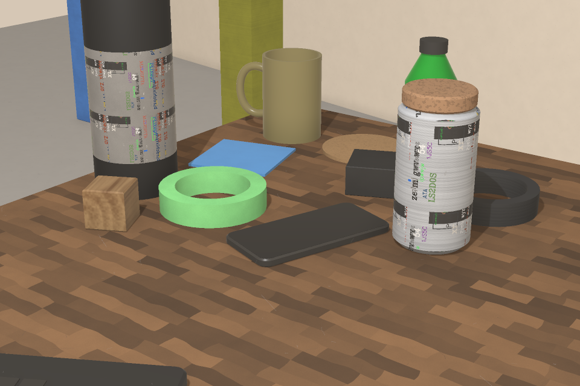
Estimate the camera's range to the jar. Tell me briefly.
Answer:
It's roughly 80.3 centimeters from the lens.
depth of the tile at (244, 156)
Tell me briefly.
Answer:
107.7 centimeters from the camera.
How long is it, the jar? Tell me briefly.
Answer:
around 15.7 centimeters
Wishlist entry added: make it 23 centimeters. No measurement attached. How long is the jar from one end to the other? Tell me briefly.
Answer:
It's 15.7 centimeters long.
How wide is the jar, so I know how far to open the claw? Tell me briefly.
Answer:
I'd estimate 7 centimeters.
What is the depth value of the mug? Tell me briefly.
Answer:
Depth: 110.5 centimeters.
